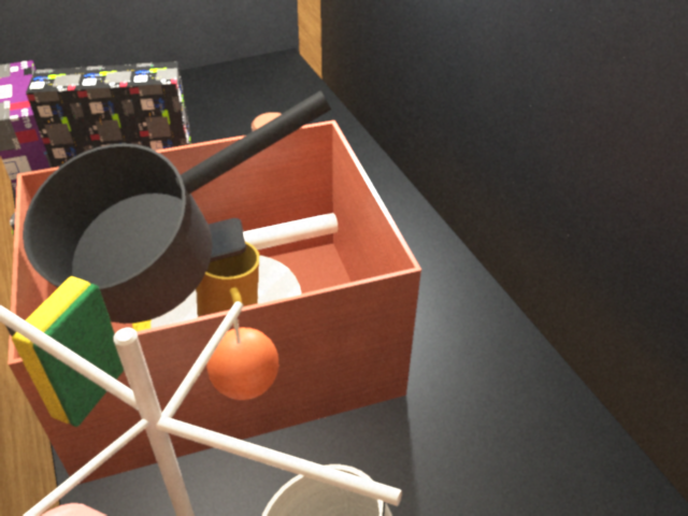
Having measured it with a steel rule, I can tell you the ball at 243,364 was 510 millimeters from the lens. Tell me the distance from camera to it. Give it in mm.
No need to estimate: it's 510 millimeters.
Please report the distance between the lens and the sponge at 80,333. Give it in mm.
It's 450 millimeters away.
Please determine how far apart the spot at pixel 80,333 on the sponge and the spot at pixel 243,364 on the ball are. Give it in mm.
I get 121 millimeters.
